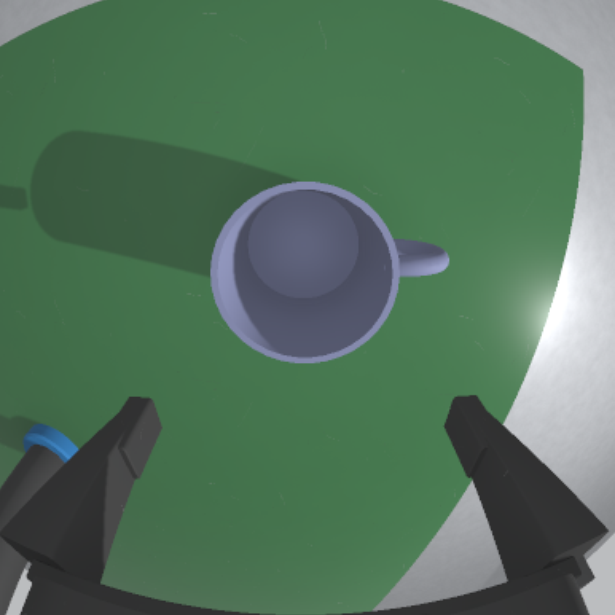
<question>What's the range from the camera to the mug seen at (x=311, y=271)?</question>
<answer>I'd say 21 cm.</answer>
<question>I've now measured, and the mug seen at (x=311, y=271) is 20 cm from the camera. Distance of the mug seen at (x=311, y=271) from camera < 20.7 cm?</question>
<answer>yes</answer>
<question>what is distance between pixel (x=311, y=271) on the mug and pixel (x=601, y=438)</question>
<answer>It comes to 210.8 cm.</answer>
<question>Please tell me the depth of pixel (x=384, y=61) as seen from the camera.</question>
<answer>It's 15.6 cm away.</answer>
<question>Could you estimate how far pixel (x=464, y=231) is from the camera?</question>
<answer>Depth: 19.5 cm.</answer>
